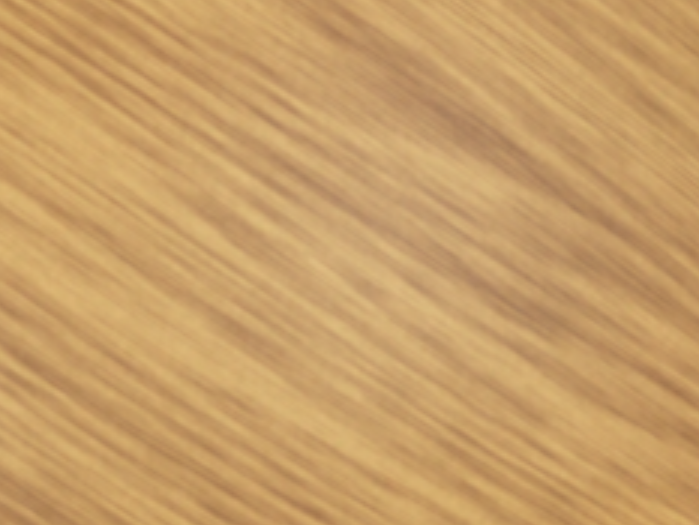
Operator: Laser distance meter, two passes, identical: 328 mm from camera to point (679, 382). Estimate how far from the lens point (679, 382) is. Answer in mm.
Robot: 328 mm from the camera.
